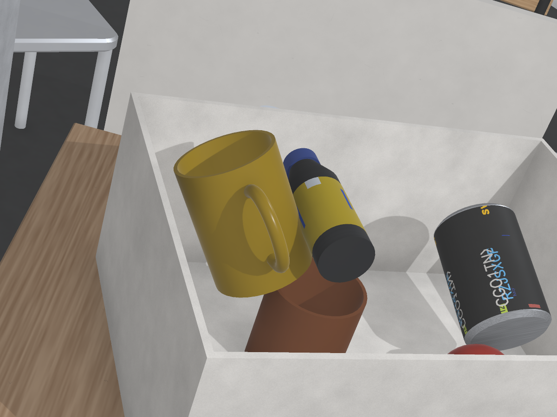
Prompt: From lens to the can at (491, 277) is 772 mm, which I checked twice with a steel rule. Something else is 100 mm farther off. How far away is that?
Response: 872 mm

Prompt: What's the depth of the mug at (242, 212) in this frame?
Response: 686 mm

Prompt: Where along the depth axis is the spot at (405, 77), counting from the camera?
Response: 1348 mm

